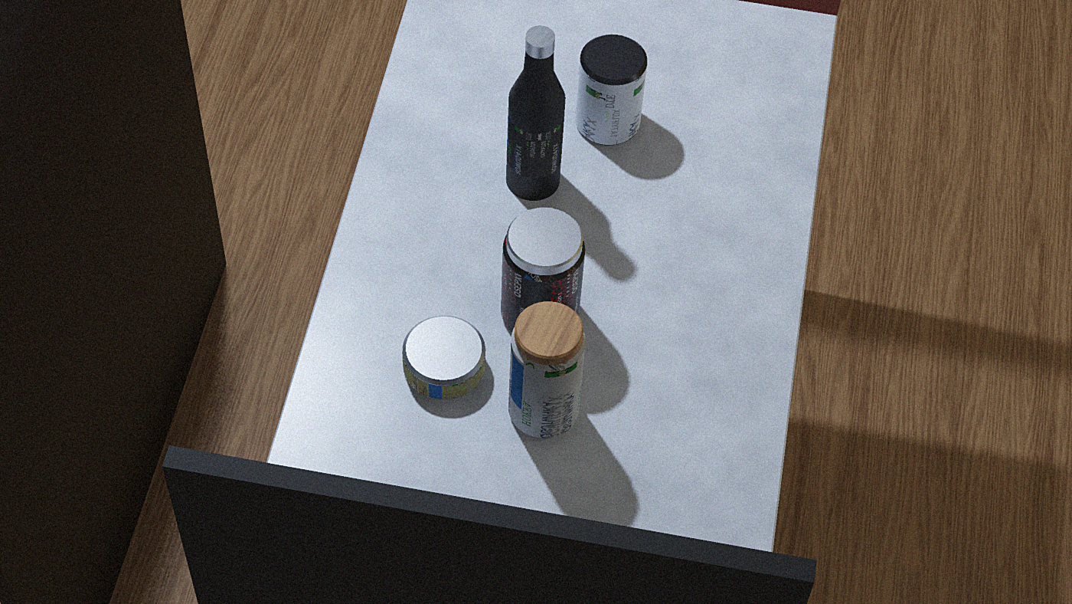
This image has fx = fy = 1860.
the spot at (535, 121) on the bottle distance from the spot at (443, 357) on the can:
0.27 m
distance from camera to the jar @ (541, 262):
1.84 m
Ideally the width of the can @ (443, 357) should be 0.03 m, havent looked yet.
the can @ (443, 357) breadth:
0.08 m
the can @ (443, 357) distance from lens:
1.89 m
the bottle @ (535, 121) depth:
1.94 m
